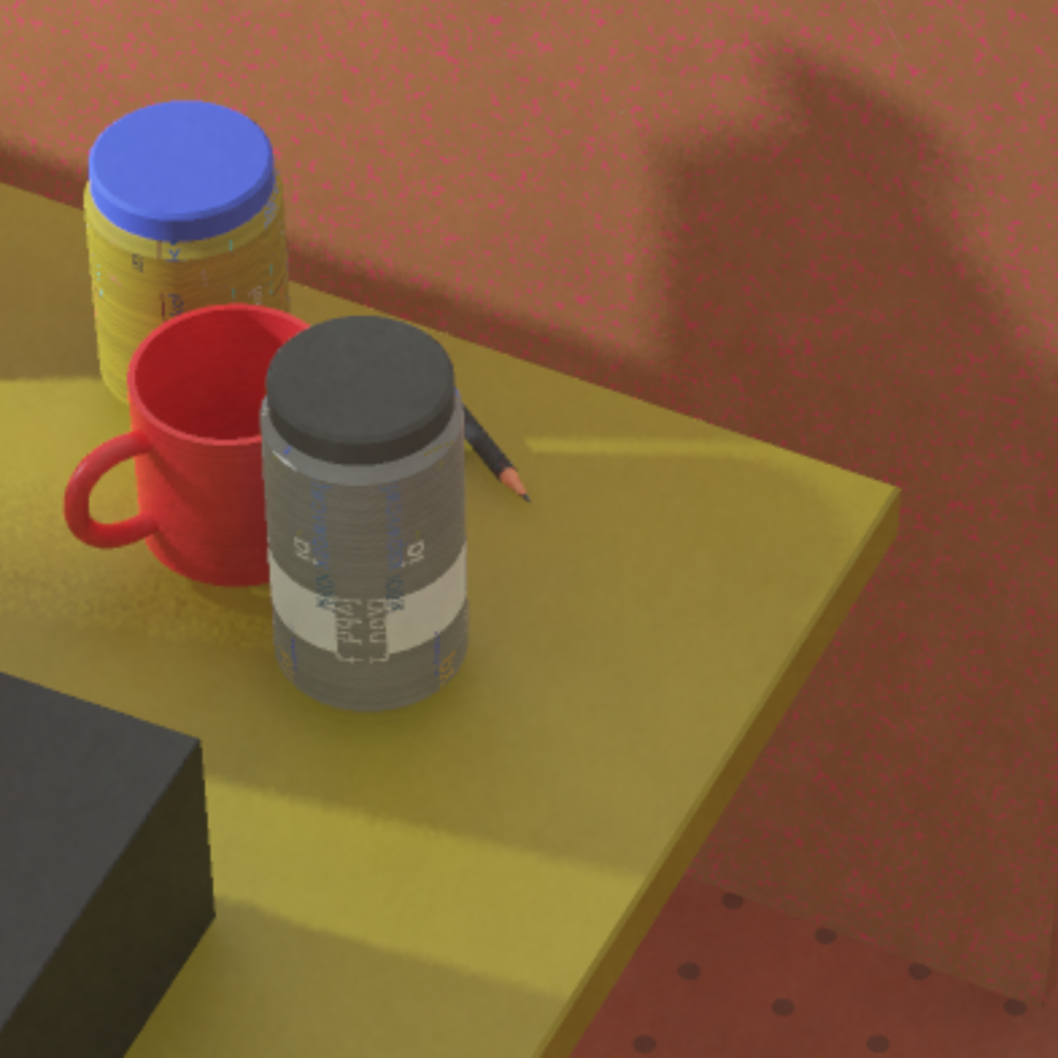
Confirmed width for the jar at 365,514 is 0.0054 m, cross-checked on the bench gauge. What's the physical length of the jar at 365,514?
That's around 0.16 m.
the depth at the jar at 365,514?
Its depth is about 1.6 m.
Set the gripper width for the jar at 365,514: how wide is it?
Roughly 0.07 m. The 0.0054 m figure must have the wrong number or unit.
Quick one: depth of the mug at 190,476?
The camera is 1.69 m from the mug at 190,476.
